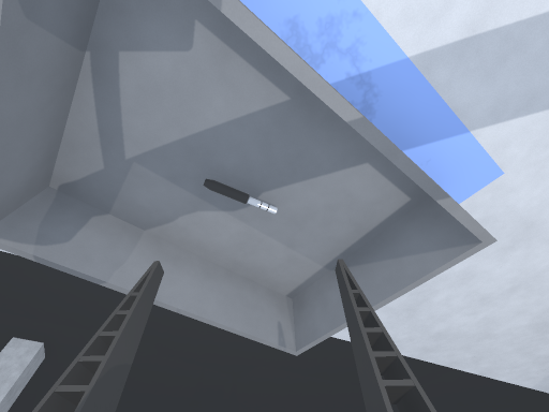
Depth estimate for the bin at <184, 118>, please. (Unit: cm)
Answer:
Roughly 18.8 centimetres.
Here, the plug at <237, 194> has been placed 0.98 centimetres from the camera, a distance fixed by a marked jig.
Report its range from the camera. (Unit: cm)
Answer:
It looks closer to 21.8 centimetres, so I'd double-check that 0.98 centimetres.
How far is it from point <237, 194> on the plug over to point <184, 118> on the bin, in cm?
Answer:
About 7.3 centimetres.
